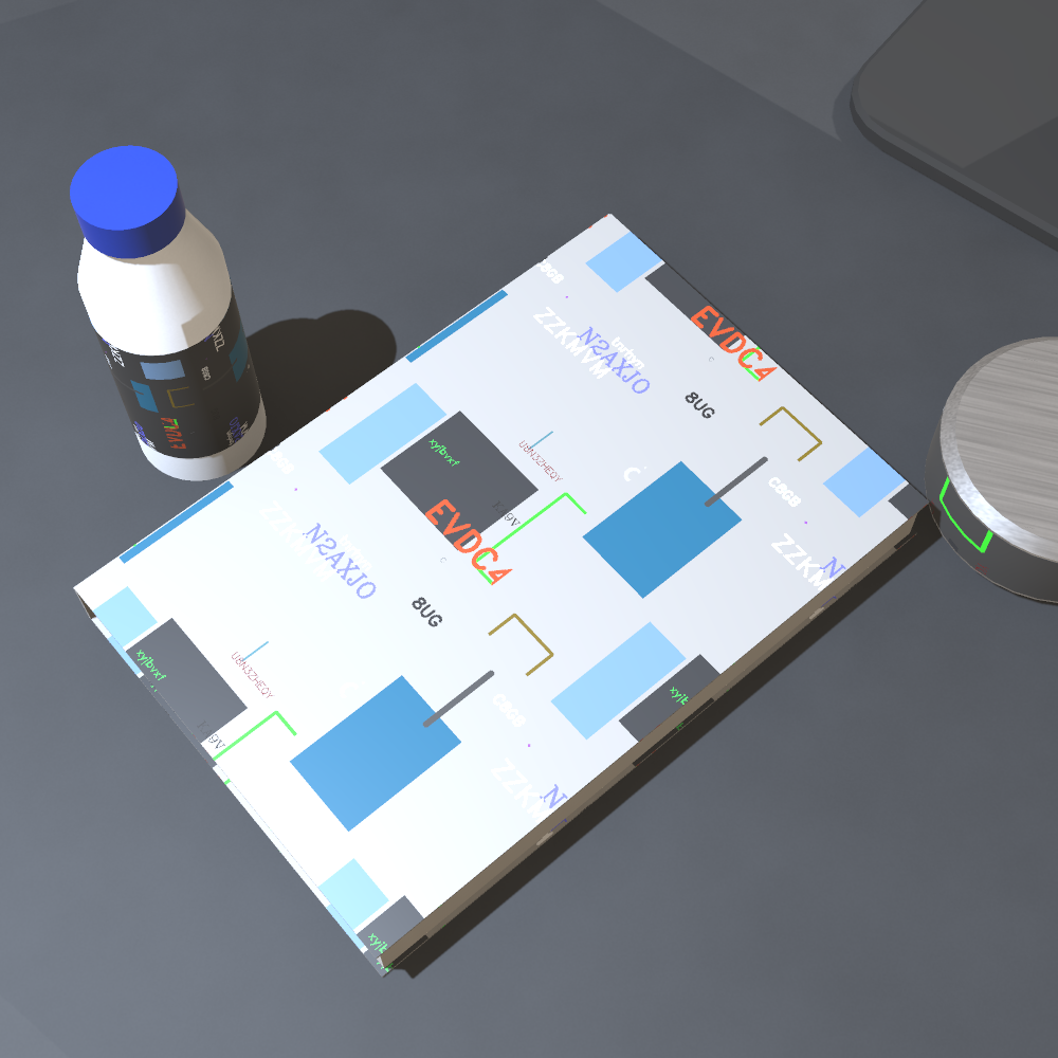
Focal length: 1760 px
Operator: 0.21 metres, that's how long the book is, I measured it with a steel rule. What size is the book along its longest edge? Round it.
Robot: 0.21 metres
